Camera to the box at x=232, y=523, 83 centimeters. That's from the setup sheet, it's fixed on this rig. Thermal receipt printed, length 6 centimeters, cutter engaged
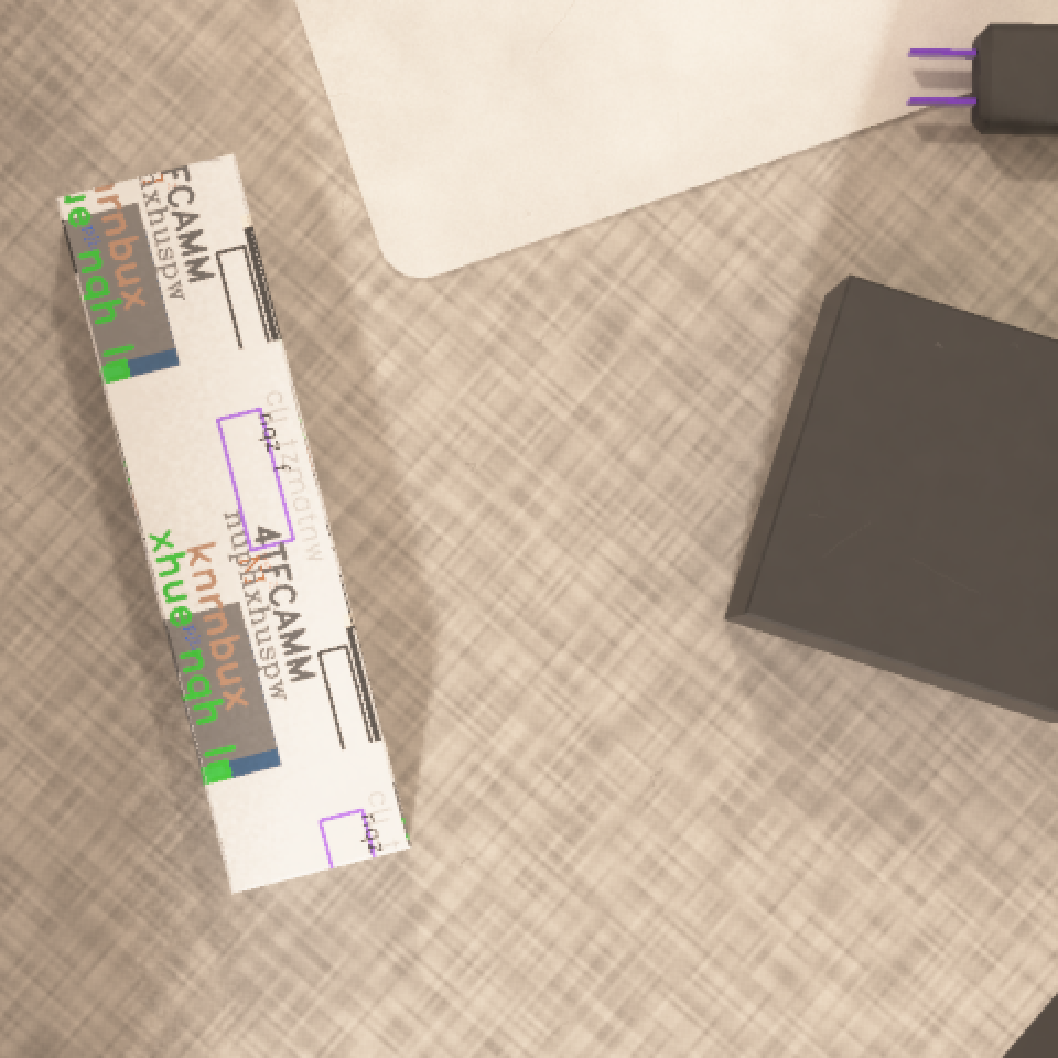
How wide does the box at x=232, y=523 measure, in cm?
approximately 3.6 centimetres

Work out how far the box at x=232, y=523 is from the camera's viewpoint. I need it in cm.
83 centimetres

